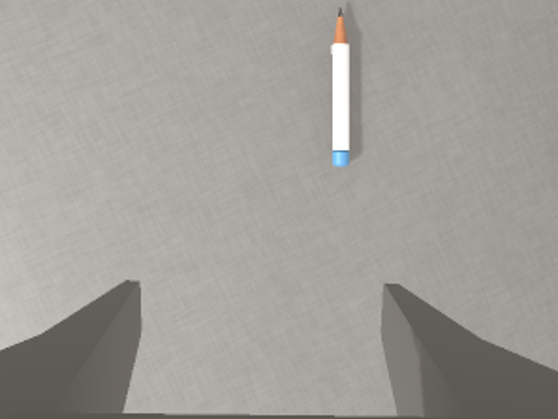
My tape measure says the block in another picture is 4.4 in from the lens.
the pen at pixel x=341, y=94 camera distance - 16 in
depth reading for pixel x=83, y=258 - 16.2 in
